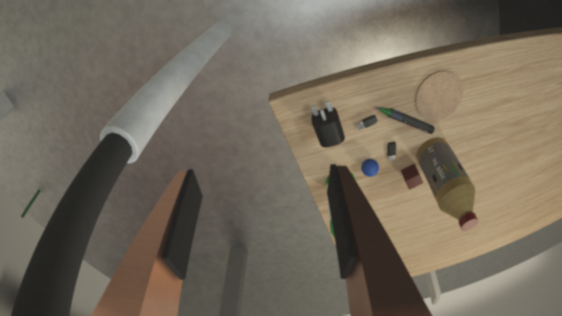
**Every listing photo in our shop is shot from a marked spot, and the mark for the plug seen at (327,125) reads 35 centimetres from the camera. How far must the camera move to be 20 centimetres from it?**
15 centimetres

